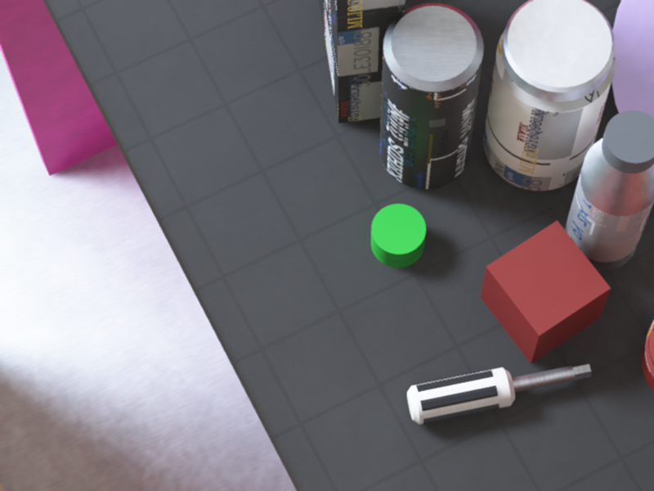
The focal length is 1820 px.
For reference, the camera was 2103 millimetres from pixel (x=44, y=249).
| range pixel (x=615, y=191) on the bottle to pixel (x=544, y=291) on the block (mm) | 80 |
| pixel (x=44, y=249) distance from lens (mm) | 2103 |
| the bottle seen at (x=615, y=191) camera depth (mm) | 1043 |
